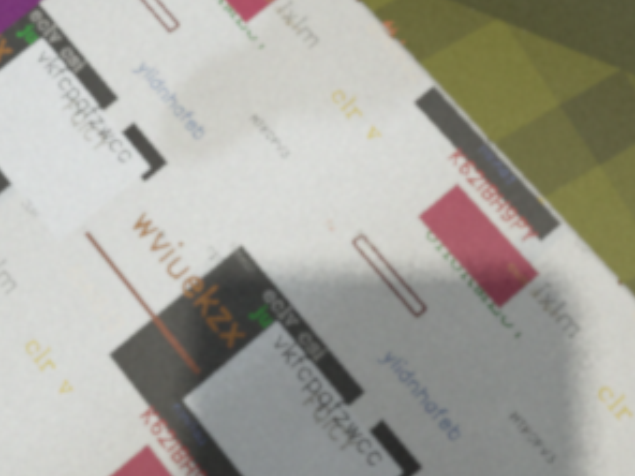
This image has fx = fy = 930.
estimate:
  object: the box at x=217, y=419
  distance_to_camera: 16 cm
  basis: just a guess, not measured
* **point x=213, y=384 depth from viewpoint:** 14 cm
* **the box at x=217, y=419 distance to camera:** 14 cm
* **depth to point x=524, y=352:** 14 cm
